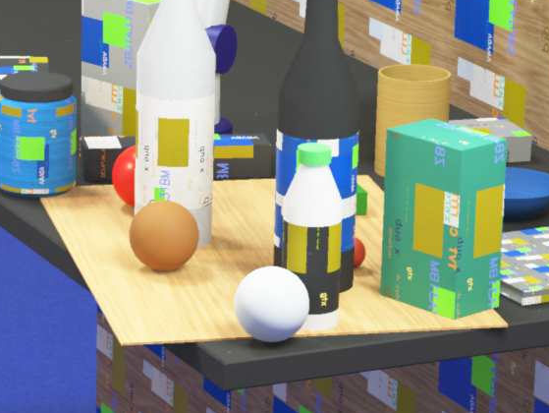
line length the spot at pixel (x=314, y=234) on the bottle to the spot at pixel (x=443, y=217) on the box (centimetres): 13
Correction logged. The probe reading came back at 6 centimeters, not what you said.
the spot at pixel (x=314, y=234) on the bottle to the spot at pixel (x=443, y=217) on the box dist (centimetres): 6
